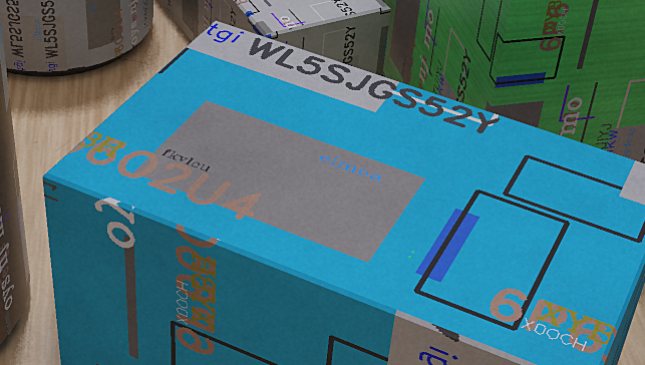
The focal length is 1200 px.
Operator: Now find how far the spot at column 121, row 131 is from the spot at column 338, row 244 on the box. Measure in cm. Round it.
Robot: Roughly 6 cm.
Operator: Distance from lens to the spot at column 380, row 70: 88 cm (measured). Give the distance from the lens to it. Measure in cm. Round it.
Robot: You said it's 88 cm.
